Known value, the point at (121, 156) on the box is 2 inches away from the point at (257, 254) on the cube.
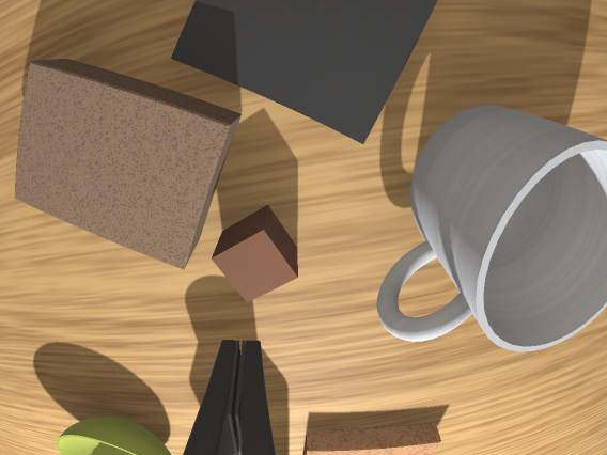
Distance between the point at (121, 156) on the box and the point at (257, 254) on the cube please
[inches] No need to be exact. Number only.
2
